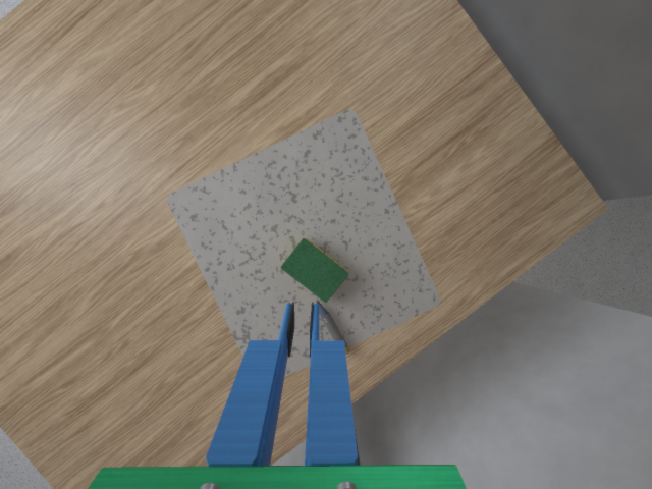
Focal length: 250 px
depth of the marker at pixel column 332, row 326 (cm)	41.8
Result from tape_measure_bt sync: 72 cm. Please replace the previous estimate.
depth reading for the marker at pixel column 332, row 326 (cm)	72
